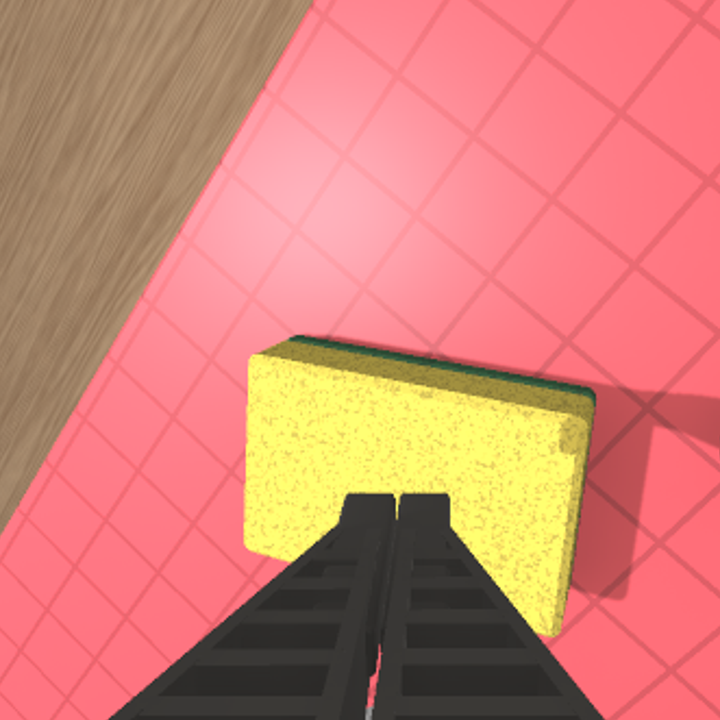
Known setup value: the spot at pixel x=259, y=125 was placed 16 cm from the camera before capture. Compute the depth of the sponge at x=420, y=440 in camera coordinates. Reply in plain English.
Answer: The range from the camera to the sponge at x=420, y=440 is 14.1 cm.
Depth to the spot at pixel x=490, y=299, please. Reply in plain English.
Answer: The depth of the spot at pixel x=490, y=299 is 14.8 cm.
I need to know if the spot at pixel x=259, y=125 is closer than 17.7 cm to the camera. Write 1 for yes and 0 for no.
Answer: 1
